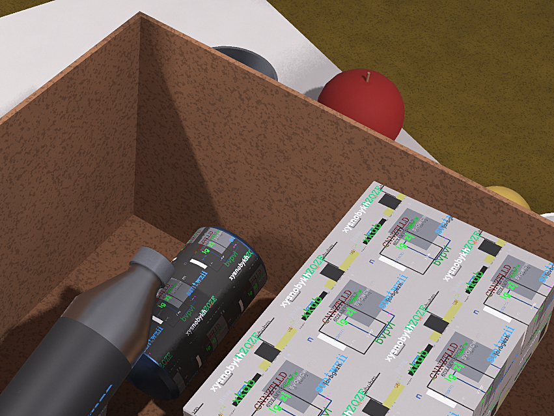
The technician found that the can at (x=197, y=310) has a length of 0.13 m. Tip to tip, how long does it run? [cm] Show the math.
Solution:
Actual size ≈ 13.0 cm (given)
Answer: 13.0 cm
